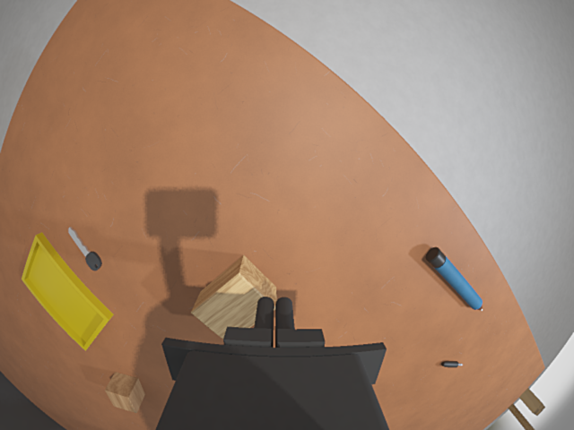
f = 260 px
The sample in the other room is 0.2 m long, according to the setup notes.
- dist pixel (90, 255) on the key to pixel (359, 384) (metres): 0.242
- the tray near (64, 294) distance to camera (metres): 0.198
